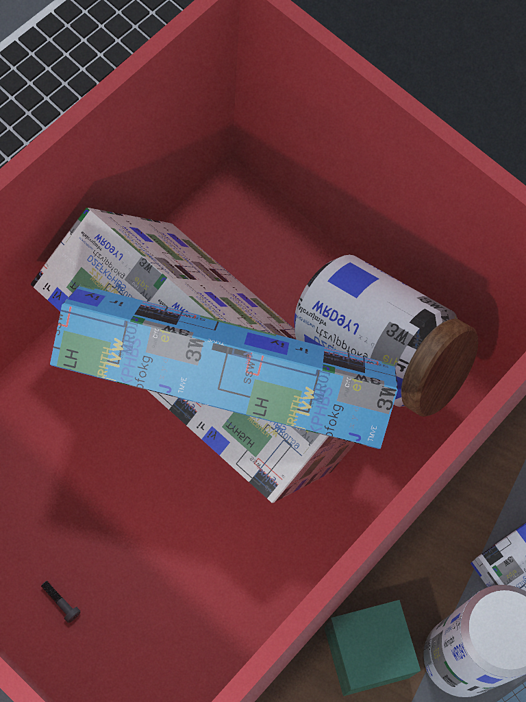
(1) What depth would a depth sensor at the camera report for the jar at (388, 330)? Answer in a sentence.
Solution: The jar at (388, 330) is at a depth of 780 mm.
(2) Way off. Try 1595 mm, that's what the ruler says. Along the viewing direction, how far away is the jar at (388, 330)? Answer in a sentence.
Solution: Relative to the camera, the jar at (388, 330) sits at a depth of 1595 mm.
